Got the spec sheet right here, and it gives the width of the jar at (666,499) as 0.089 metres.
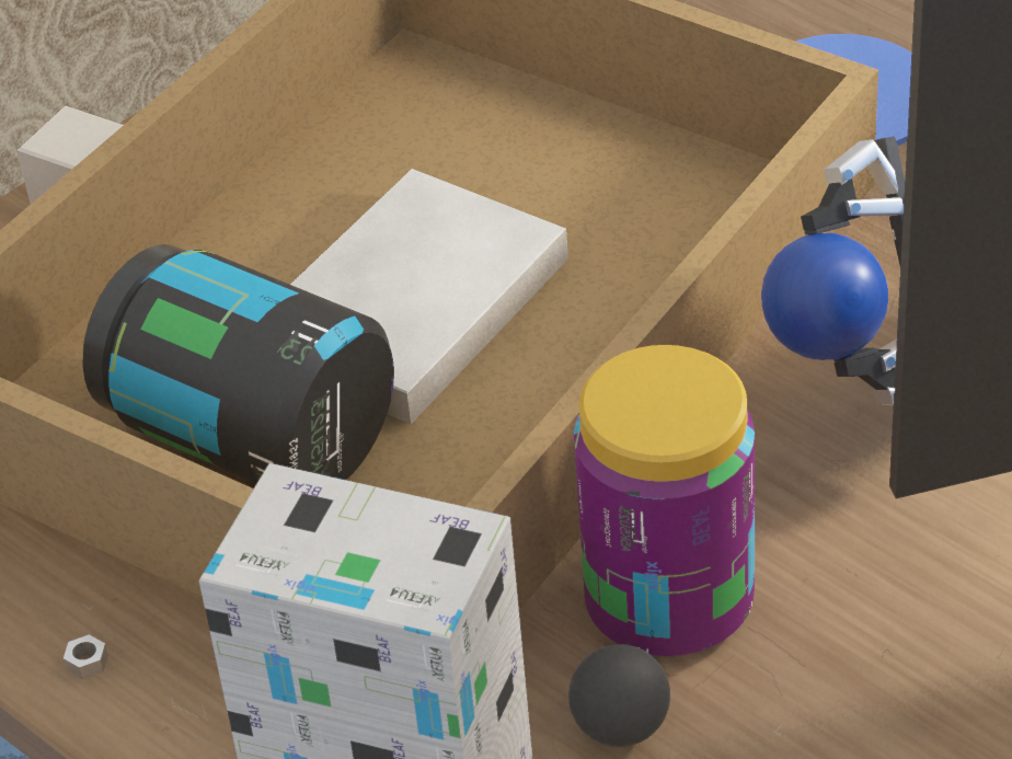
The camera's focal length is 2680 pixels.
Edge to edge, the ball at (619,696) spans 0.051 metres.
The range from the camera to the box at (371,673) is 1.202 metres.
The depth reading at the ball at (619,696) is 1.344 metres.
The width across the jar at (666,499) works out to 0.089 metres.
